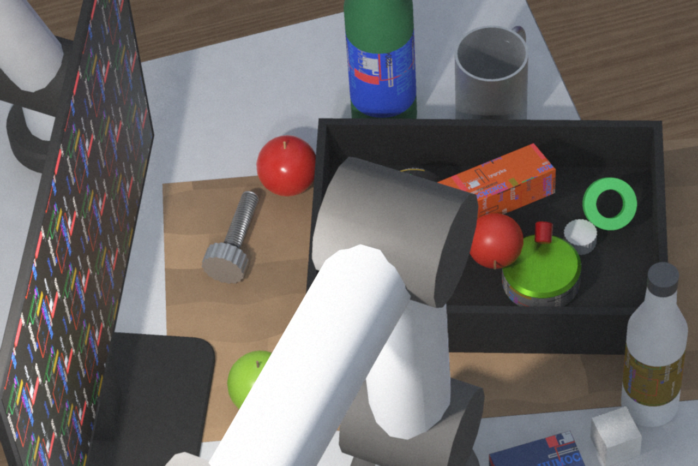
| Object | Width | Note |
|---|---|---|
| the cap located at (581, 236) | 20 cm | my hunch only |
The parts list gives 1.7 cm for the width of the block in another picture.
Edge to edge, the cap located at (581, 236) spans 4 cm.
